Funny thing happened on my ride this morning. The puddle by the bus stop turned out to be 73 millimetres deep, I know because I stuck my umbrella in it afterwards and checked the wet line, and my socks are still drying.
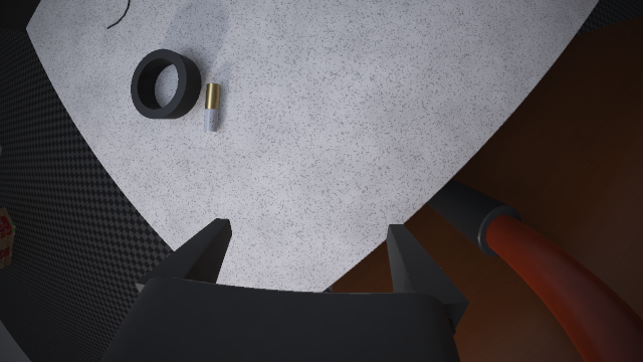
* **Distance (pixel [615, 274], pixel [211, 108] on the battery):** 595 millimetres
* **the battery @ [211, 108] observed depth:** 377 millimetres
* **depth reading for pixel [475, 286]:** 423 millimetres
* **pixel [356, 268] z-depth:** 864 millimetres
